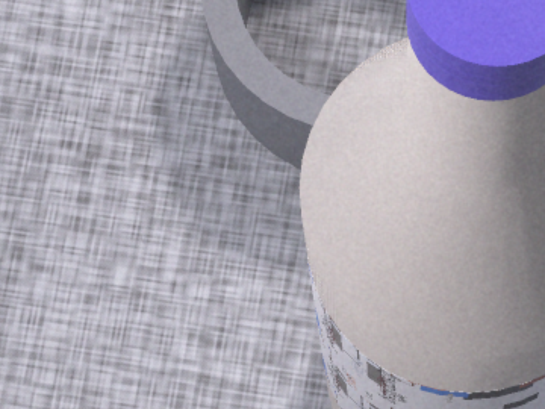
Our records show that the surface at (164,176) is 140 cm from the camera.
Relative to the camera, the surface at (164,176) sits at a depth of 140 cm.
